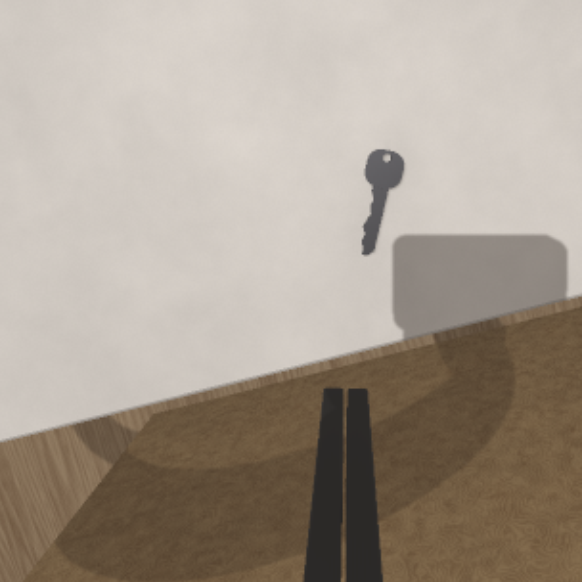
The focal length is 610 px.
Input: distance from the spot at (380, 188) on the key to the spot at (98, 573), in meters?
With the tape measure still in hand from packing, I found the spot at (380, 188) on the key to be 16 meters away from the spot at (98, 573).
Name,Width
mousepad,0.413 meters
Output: About 0.6 meters, going by the photo. Is 16 meters a typo?
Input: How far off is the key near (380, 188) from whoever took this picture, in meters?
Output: Looks like 0.286 meters.
